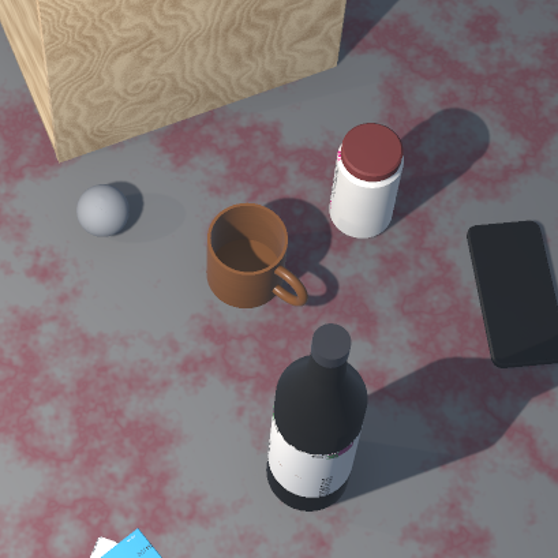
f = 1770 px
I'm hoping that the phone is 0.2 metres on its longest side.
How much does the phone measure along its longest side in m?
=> 0.15 metres.
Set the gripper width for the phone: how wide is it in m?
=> 0.07 metres.
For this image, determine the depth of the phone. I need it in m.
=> 1.69 metres.
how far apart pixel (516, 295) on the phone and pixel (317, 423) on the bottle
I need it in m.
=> 0.35 metres.
